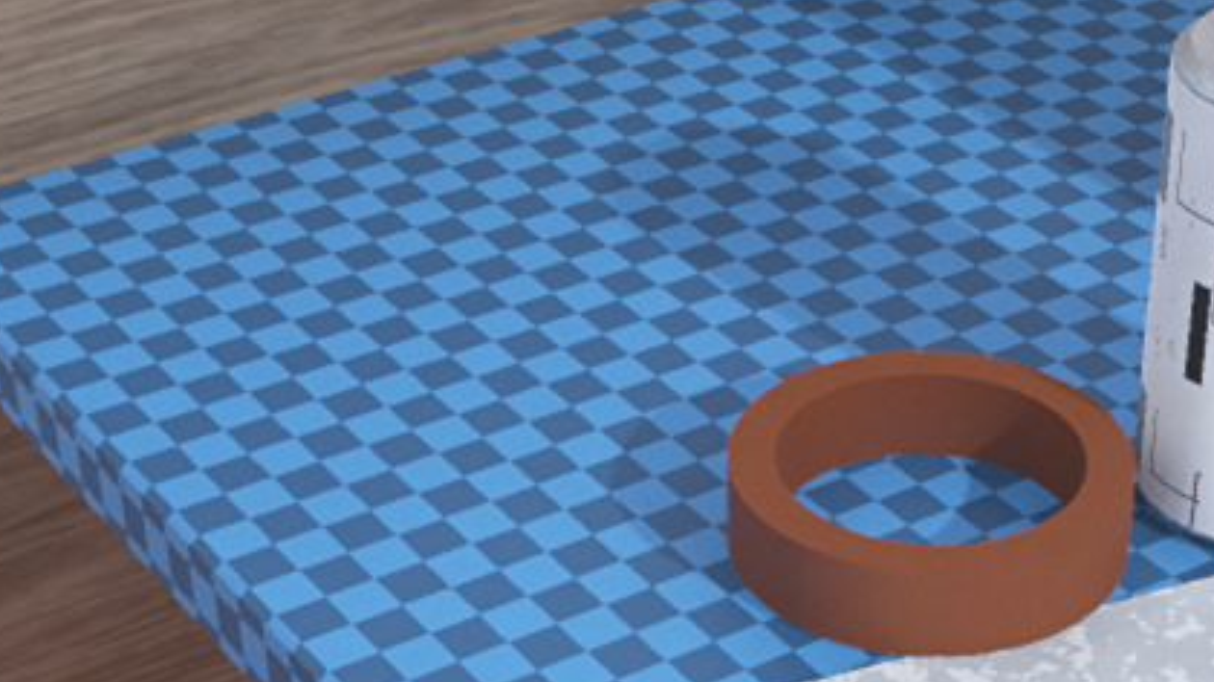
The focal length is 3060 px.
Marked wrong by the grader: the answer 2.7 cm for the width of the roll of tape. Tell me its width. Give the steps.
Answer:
Distance from the camera ≈ 72.8 cm
Endpoints: (726, 504), (1131, 504)
Size in the image = 1131 - 726 = 405 px
Physical size = distance from the camera × size in the image / focal length = 72.8 × 405 / 3060 = 9.6 cm
